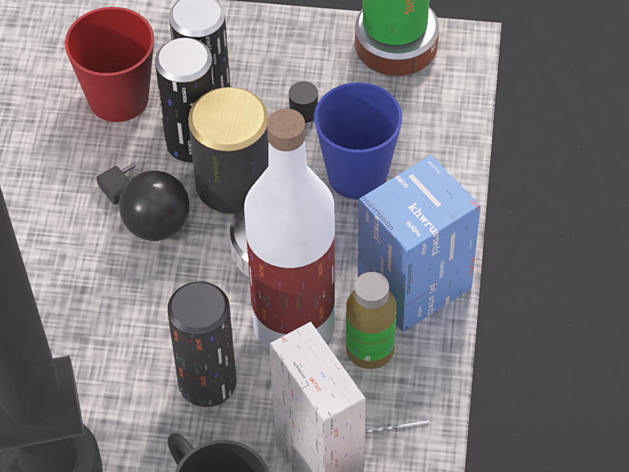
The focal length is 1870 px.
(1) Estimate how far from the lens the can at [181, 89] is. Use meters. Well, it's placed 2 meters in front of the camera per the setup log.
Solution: 2
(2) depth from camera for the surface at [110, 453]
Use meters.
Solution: 1.91
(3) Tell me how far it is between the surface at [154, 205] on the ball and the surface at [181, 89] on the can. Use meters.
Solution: 0.13
